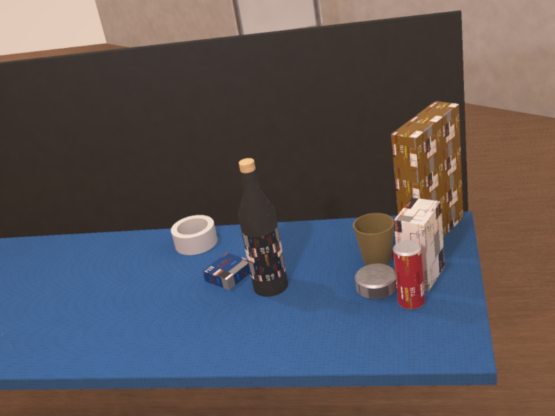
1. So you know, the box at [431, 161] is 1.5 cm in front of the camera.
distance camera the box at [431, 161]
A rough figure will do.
Roughly 1.5 m. The 1.5 cm figure must have the wrong number or unit.
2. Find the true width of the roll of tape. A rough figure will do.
0.1 m
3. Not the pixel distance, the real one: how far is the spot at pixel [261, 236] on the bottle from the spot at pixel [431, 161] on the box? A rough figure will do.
0.4 m
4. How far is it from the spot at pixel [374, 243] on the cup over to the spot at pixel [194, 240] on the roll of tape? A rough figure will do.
0.4 m
